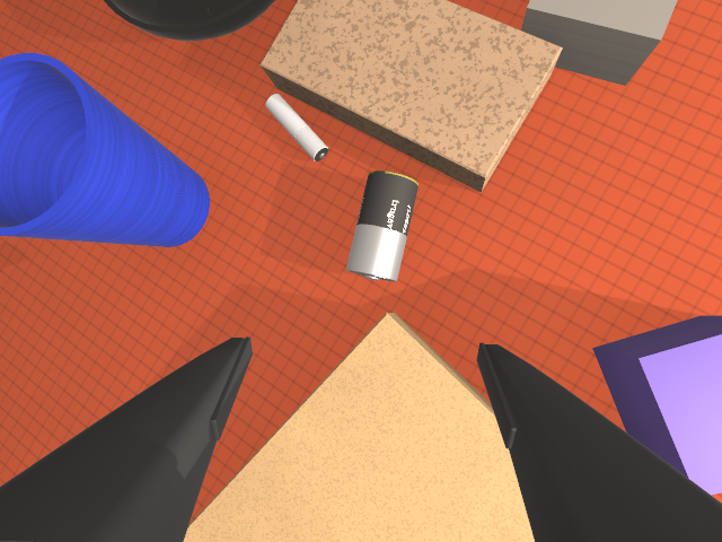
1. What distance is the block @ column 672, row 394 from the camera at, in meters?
0.15m
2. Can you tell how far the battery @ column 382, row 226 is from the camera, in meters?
0.2m
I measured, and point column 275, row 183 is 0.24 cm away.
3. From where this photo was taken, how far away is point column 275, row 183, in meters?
Roughly 0.241m. The 0.24 cm figure must have the wrong number or unit.
